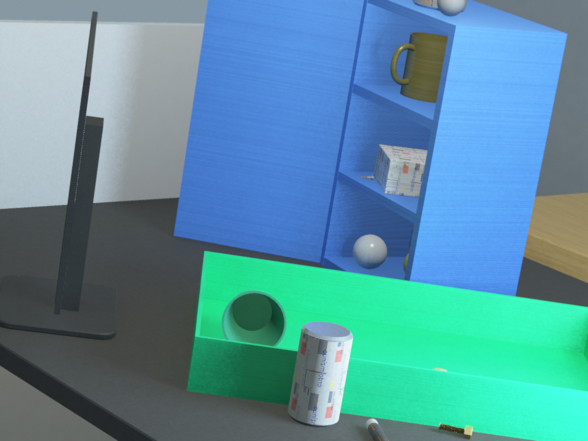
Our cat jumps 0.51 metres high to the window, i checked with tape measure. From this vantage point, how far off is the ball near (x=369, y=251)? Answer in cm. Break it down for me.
True span ≈ 5.5 cm
Endpoints: (353, 251), (386, 251)
Span in pixels = 386 - 353 = 33 px
Focal length ≈ 1820 px
Distance = focal length * true span / span in pixels = 1820 * 5.5 / 33 = 303.3 cm
